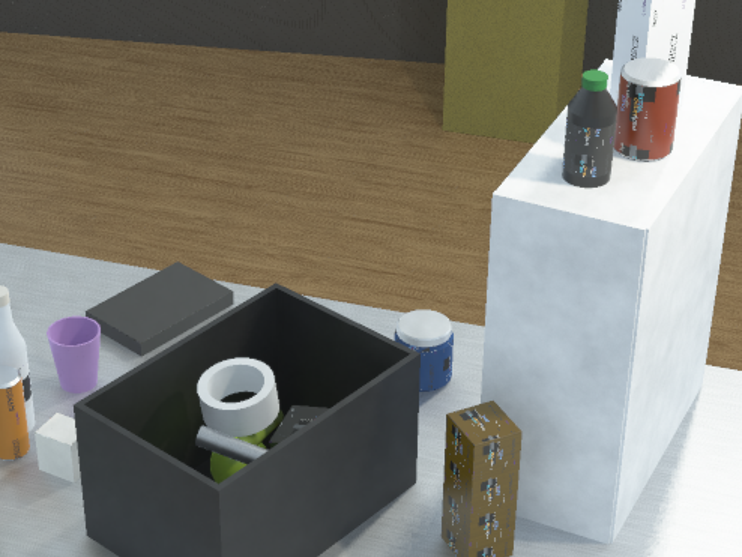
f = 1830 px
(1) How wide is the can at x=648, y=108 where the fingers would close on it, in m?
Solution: 0.07
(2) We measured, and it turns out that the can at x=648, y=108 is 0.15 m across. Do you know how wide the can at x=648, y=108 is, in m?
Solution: 0.15
